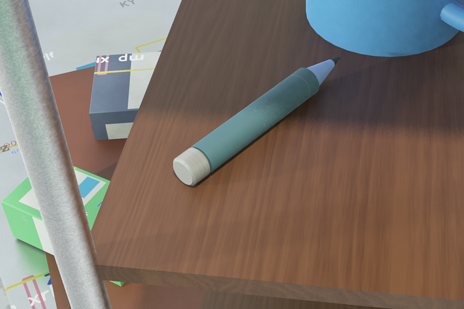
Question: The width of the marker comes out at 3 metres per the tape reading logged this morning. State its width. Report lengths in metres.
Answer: About 0.012 metres, going by the photo. Is 3 metres a typo?

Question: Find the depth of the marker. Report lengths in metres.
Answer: 0.317 metres

